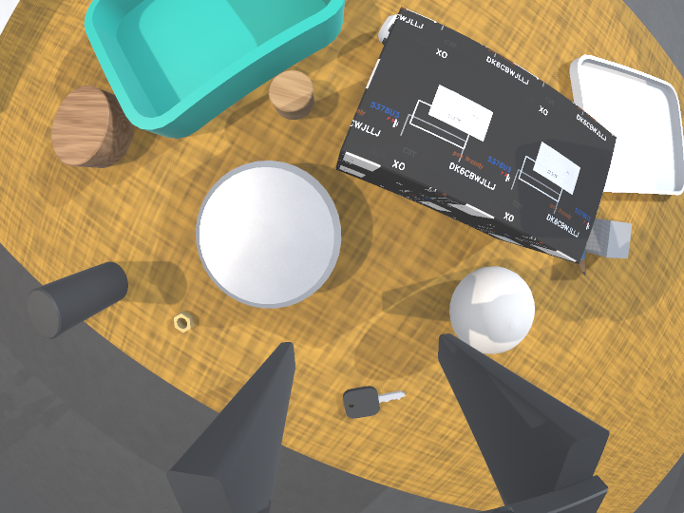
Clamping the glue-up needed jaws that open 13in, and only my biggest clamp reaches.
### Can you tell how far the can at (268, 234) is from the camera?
Somewhere near 7.2in.

